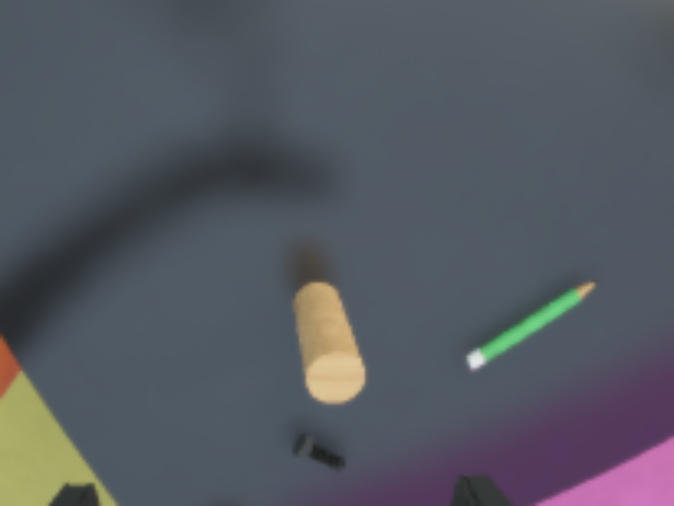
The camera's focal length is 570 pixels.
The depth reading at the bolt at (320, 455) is 37.3 cm.
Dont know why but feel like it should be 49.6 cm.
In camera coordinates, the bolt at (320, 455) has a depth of 37.3 cm.
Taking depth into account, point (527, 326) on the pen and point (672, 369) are 16.4 cm apart.
